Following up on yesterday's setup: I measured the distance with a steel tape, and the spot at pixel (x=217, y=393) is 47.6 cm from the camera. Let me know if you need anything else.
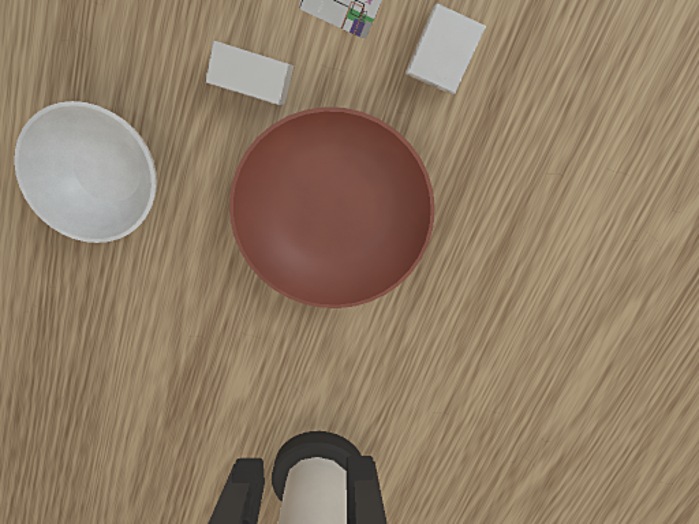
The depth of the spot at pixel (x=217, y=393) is 47.6 cm.
